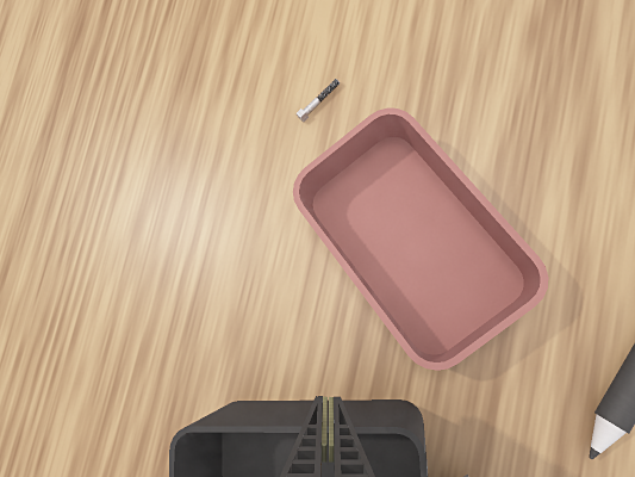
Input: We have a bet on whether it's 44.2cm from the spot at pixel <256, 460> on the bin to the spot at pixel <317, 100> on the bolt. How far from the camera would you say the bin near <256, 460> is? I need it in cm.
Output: In camera coordinates, the bin near <256, 460> has a depth of 26.3cm.
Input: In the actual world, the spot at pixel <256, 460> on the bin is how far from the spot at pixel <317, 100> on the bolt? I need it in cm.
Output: Straight-line distance, the spot at pixel <256, 460> on the bin to the spot at pixel <317, 100> on the bolt: 23.5cm.
